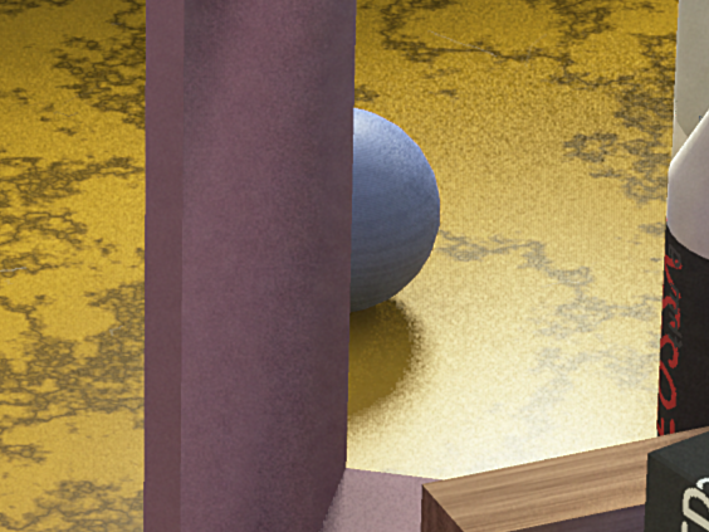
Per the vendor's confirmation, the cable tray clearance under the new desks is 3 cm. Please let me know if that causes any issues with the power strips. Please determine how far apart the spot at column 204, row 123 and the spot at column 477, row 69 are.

46 cm

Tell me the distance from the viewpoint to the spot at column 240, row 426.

151 cm

